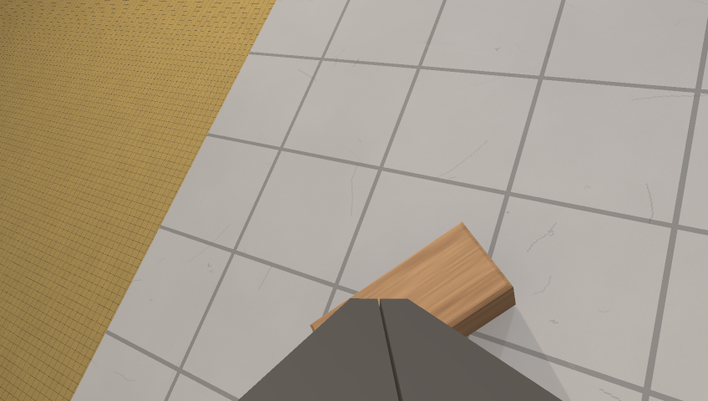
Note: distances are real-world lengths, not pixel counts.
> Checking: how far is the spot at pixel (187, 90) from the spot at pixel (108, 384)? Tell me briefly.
About 1400 millimeters, straight-line.
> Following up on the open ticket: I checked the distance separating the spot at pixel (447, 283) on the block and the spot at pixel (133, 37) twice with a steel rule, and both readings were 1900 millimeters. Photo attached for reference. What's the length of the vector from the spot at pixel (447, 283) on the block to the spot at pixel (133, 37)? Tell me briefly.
1900 millimeters
